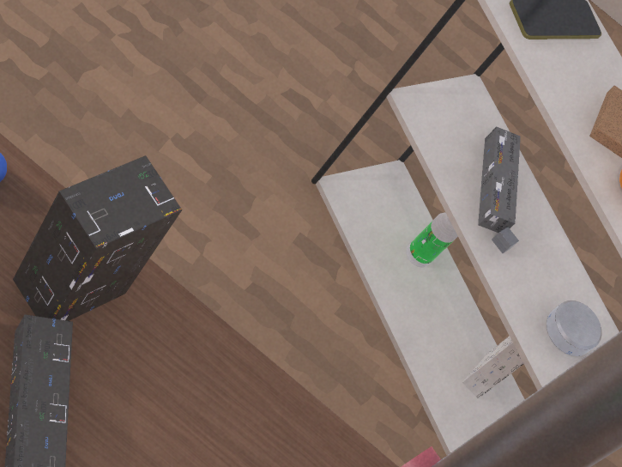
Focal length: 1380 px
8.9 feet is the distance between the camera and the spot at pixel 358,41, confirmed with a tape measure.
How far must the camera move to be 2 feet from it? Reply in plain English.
Going by the figure you gave, it's 6.9 feet.

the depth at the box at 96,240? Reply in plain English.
4 feet.

